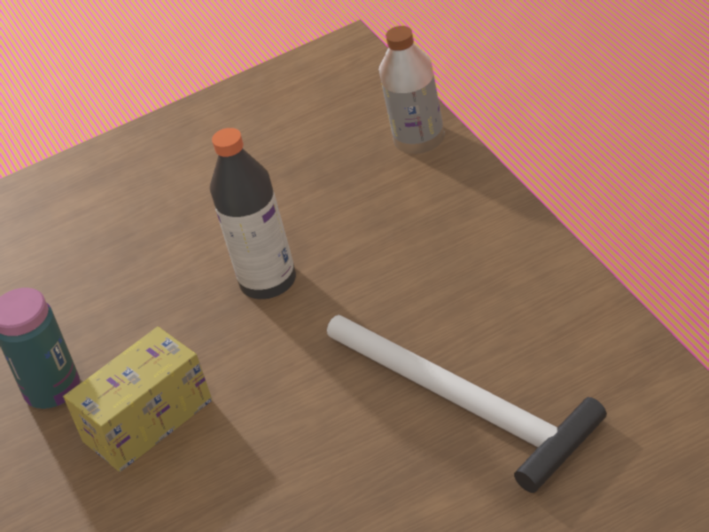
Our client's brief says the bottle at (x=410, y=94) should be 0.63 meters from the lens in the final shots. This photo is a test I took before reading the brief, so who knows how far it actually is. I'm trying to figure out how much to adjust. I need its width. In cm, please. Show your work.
Distance ≈ 196.8 cm
Edges: (383, 94), (435, 84)
Apparent size = √((435 - 383)² + (94 - 84)²) = 53 px
Focal length ≈ 1740 px
Real size = distance × apparent size / focal length = 196.8 × 53 / 1740 = 6.0 cm
